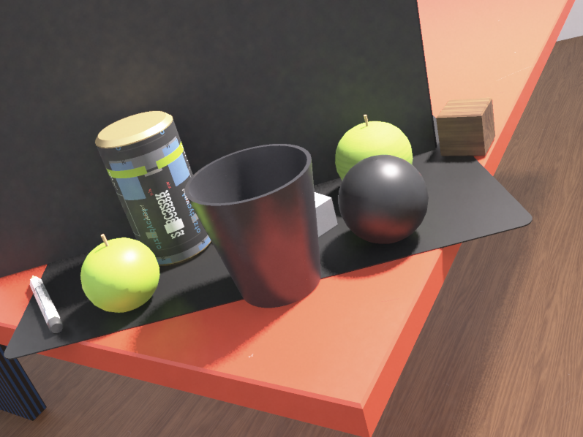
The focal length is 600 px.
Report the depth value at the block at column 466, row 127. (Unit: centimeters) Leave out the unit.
55.8
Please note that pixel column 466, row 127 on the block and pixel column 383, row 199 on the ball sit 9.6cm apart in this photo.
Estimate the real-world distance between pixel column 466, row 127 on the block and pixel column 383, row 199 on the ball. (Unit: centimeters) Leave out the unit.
9.6
